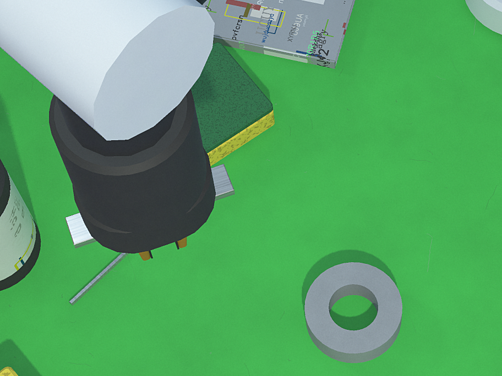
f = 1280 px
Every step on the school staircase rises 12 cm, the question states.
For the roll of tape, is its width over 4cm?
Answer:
Yes.
